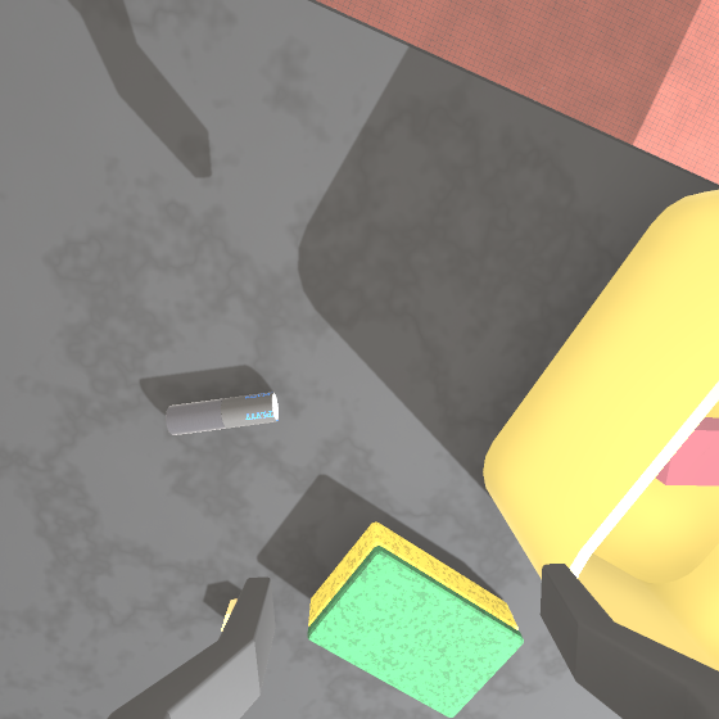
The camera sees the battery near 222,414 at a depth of 206 mm.
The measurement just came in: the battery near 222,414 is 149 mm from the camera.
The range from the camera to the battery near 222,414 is 149 mm.
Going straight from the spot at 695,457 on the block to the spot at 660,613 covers 57 mm.
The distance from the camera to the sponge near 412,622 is 160 mm.
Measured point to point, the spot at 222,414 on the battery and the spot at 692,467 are 163 mm apart.
